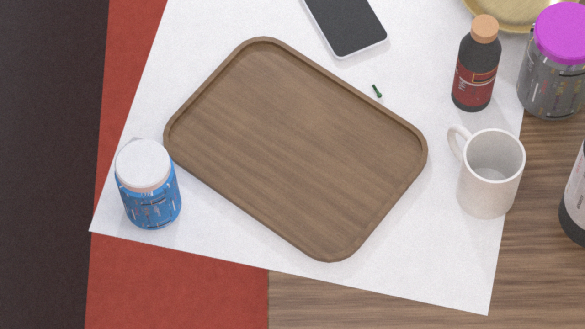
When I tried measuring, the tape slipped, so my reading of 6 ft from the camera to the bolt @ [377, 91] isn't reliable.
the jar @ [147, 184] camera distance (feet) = 4
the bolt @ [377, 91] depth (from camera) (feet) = 5
